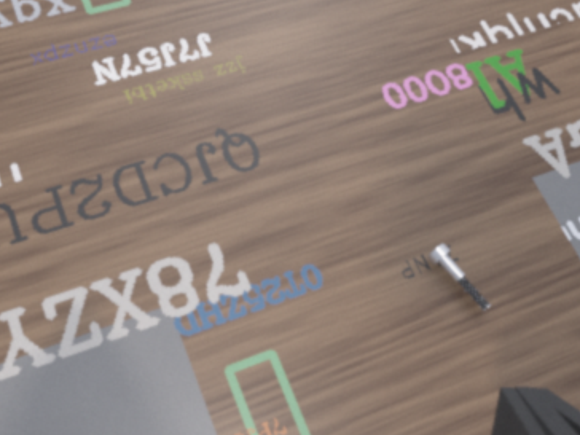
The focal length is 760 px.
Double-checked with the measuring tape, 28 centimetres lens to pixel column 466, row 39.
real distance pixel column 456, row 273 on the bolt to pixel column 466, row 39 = 9.4 centimetres
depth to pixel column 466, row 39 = 28 centimetres
